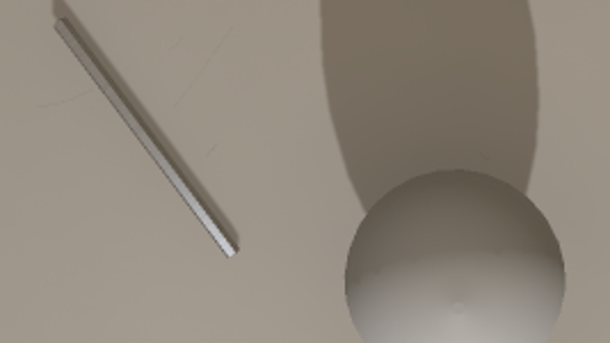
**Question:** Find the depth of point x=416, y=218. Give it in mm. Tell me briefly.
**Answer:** The z-distance from the camera to point x=416, y=218 is 241 mm.

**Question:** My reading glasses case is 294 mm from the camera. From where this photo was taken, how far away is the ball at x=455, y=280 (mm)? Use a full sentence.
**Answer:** Measured from the camera, the ball at x=455, y=280 is 233 mm away.

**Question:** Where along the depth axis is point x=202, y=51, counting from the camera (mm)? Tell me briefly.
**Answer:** The camera depth at point x=202, y=51 is 289 mm.

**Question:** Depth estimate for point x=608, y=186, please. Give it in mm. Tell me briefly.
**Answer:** The range from the camera to point x=608, y=186 is 281 mm.

